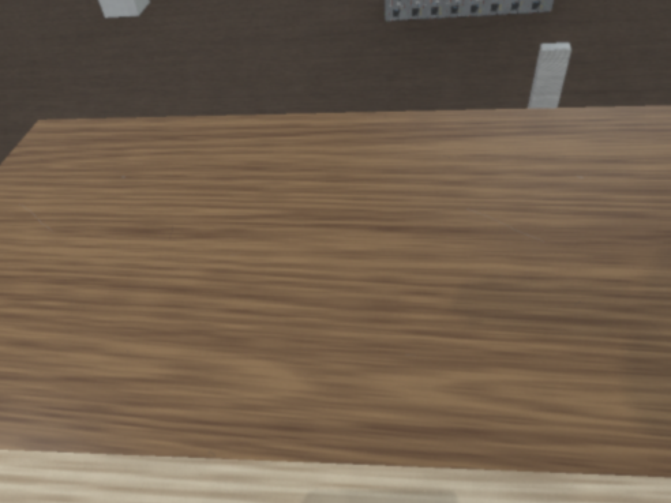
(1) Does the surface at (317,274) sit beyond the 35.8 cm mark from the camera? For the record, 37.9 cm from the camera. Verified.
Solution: Yes.
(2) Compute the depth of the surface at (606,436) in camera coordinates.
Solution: 28.6 cm.
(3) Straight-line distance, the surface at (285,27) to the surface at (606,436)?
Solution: 344 cm.
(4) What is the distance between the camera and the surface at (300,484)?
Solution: 27.7 cm.
